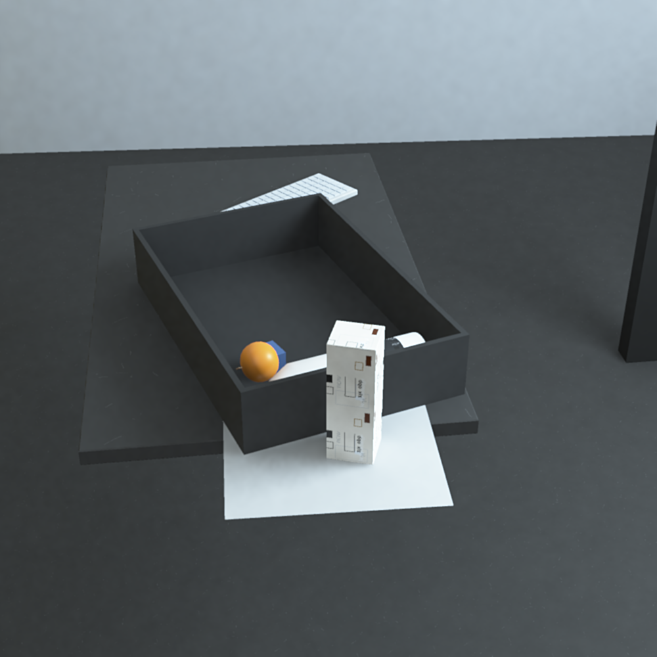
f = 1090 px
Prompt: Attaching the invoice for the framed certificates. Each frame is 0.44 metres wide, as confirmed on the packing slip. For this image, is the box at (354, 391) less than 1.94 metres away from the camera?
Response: Yes.

